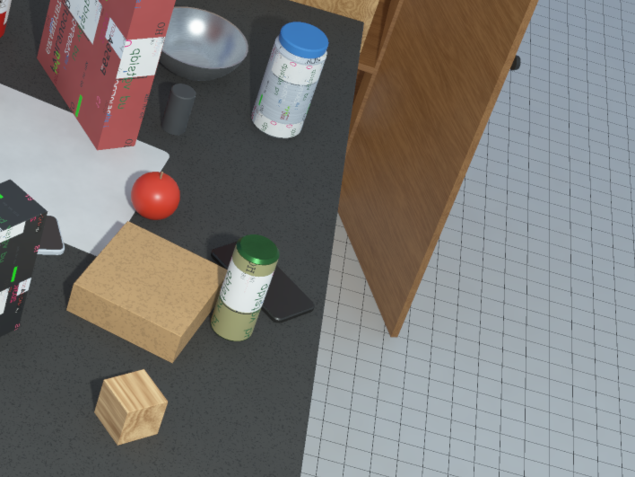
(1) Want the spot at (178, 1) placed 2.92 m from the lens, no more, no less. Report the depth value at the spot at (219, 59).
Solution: 2.84 m
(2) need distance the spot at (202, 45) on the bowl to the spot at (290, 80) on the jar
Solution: 0.22 m
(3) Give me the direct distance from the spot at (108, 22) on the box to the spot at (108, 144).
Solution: 0.17 m
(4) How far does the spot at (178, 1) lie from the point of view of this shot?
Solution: 2.94 m
